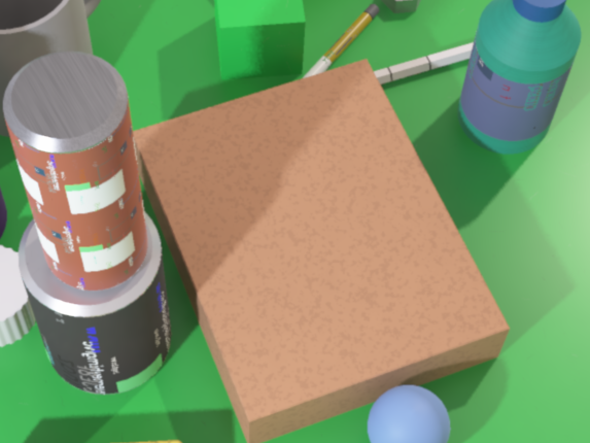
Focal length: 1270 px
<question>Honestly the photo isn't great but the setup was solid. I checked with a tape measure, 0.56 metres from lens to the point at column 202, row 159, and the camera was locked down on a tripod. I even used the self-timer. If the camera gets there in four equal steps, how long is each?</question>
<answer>0.14 metres</answer>
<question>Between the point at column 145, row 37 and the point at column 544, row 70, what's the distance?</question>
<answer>0.2 metres</answer>
